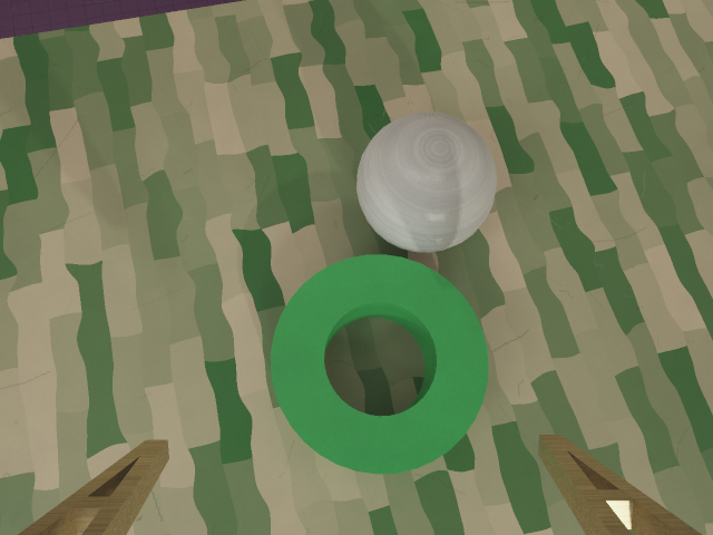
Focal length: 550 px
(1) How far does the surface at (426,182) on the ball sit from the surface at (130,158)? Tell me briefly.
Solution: Estimated: 10.6 centimetres.
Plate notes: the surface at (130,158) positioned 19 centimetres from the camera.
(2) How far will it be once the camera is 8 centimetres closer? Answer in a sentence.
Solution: That would be 11 centimetres.
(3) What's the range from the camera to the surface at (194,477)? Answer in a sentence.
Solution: The depth is 16 centimetres.
